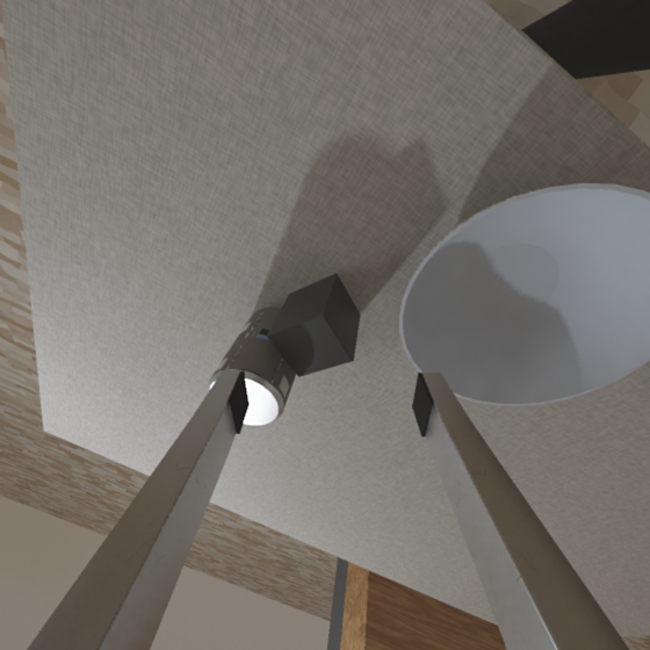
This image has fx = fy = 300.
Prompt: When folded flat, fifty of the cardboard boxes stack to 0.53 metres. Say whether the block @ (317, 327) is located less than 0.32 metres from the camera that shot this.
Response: Yes.

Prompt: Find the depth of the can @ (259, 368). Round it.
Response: That's 0.27 metres.

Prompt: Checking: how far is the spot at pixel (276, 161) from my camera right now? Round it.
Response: I'd say 0.26 metres.

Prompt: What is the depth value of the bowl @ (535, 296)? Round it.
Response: Close to 0.28 metres.

